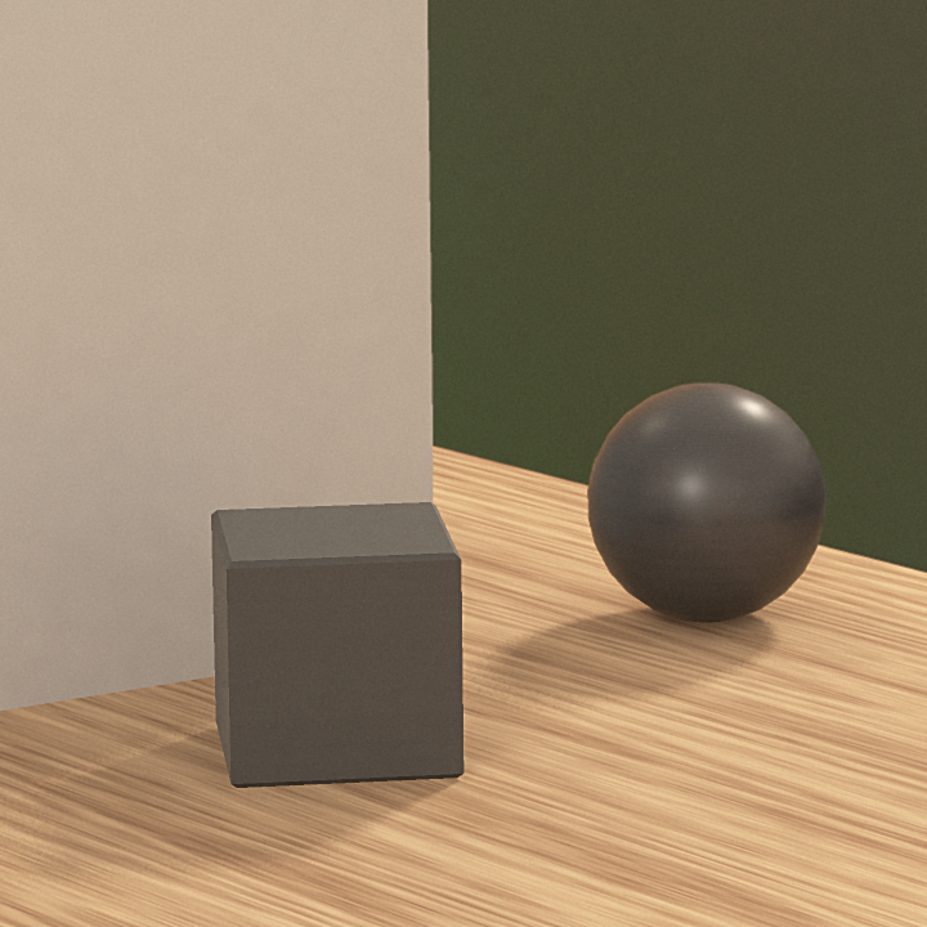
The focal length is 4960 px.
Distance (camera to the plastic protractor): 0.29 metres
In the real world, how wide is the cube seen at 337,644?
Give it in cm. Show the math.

Depth ≈ 91.5 cm
Edges: (214, 649), (461, 640)
Size in pixels = √((461 - 214)² + (649 - 640)²) = 247 px
True size = depth × size in pixels / focal length = 91.5 × 247 / 4960 = 4.6 cm
